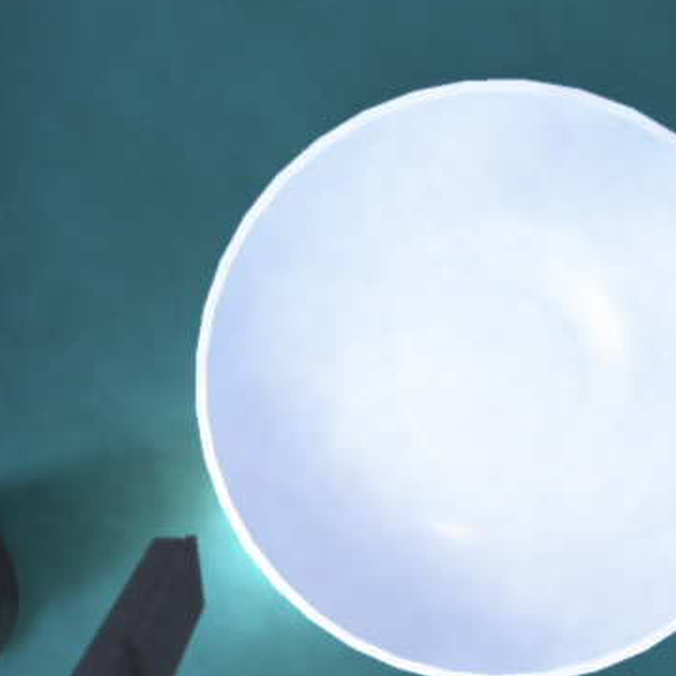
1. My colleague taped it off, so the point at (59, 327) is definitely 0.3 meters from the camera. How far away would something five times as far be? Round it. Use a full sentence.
It works out to 1.5 meters.
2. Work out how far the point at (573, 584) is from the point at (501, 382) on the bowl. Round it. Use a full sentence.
The 3D distance between the point at (501, 382) on the bowl and the point at (573, 584) comes to 0.07 meters.
